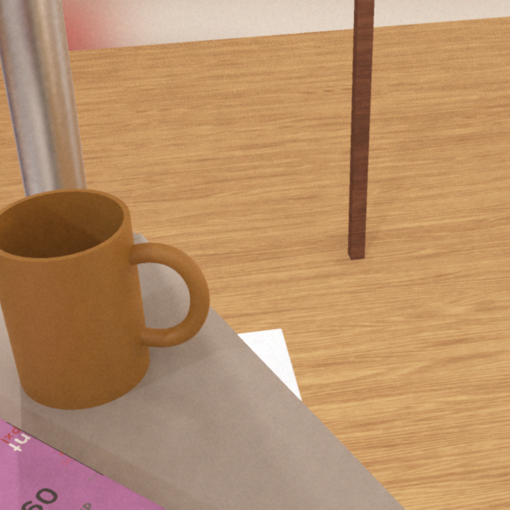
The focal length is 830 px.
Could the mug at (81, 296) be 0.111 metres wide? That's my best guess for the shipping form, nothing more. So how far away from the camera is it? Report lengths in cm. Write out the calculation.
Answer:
True size ~ 9.7 cm
Endpoints: (3, 316), (199, 266)
Size in the image = sqrt((199 - 3)**2 + (316 - 266)**2) = 202 px
Depth = focal length * true size / size in the image = 830 * 9.7 / 202 = 39.9 cm
